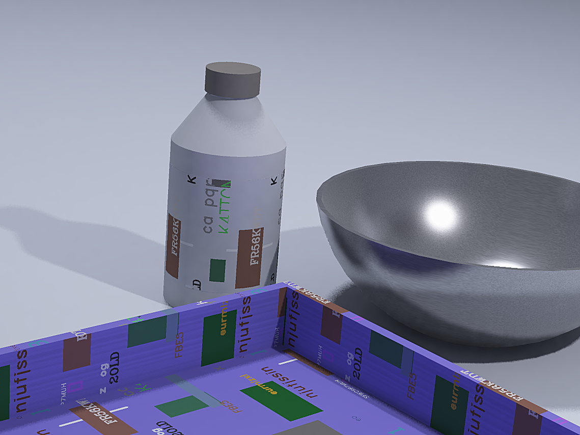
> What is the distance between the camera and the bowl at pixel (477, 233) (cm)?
85.3 cm
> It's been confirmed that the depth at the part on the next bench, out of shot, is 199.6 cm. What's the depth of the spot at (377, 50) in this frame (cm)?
150.1 cm
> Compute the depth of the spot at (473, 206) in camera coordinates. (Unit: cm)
85.7 cm
